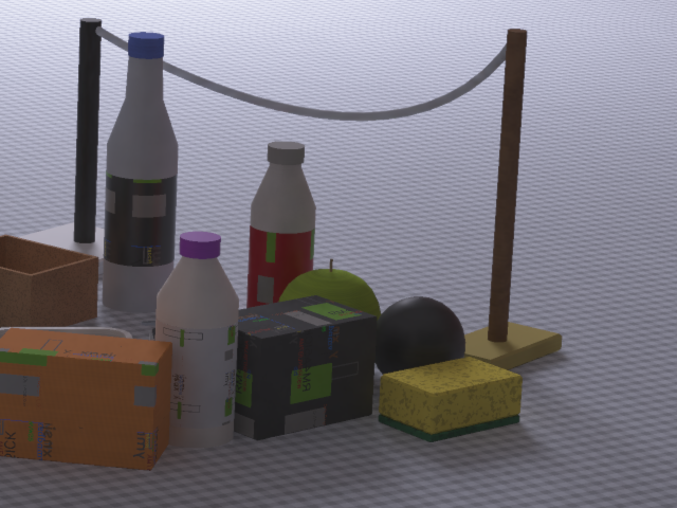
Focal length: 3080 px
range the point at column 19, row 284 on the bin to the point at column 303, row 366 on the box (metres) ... 0.32
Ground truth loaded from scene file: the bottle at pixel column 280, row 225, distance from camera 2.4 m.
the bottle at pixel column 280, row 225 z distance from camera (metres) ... 2.4
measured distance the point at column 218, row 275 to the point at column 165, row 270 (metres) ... 0.35
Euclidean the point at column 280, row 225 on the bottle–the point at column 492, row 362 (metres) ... 0.2
